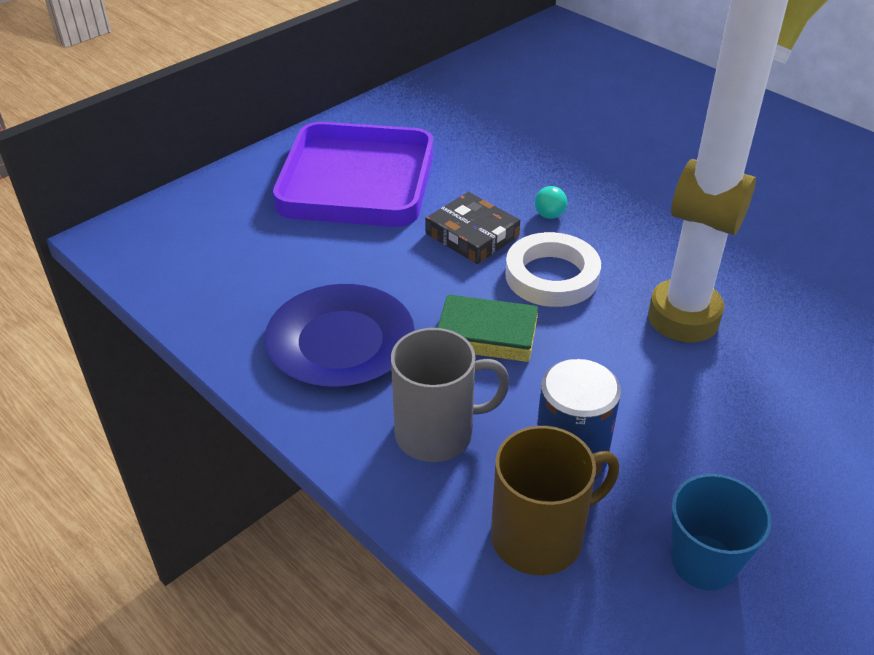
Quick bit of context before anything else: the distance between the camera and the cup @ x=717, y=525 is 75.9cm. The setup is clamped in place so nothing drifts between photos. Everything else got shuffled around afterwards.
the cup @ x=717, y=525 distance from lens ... 75.9cm
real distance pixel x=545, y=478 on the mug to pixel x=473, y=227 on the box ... 36.1cm
